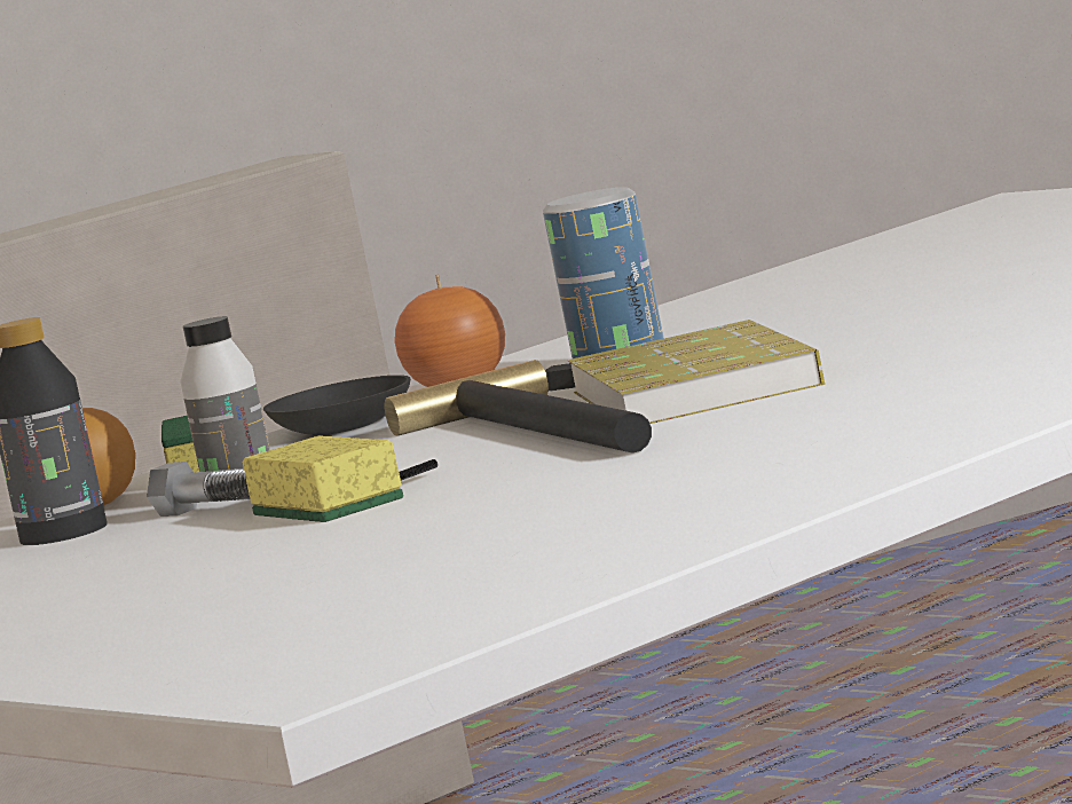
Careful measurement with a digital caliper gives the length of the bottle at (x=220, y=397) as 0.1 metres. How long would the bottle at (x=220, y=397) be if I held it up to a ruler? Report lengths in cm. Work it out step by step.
Actual size = 10.0 cm, as given
There's nothing to calculate: the length is 10.0 cm.
